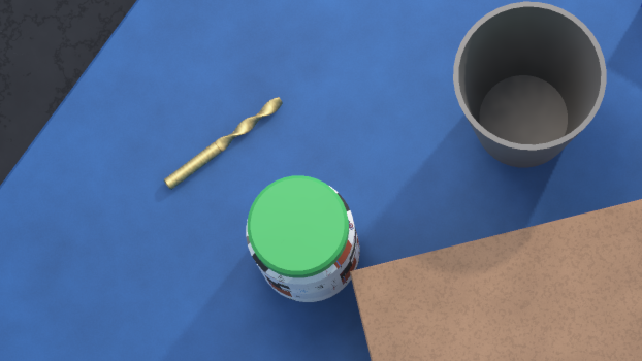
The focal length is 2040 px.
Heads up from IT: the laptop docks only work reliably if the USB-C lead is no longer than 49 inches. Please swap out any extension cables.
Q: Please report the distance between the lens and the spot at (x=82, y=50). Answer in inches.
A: 87.5 inches.
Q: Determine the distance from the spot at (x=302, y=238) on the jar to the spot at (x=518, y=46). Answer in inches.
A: 7.1 inches.
